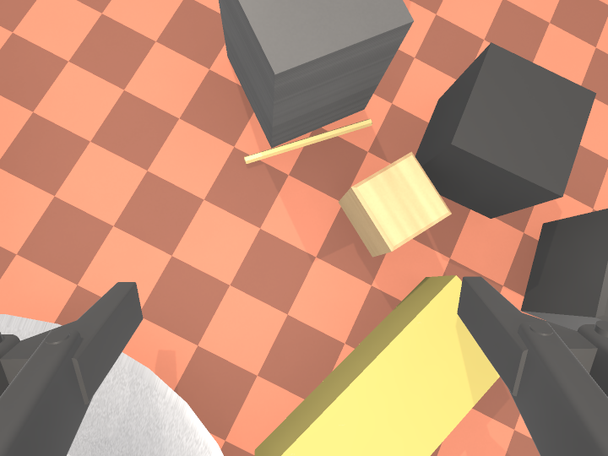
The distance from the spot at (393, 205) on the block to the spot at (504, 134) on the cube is 1.6 in.
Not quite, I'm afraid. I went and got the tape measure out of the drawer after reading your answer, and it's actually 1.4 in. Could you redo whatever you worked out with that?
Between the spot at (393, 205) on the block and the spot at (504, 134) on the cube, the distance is 1.4 in.
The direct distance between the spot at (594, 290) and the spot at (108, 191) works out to 5.9 in.
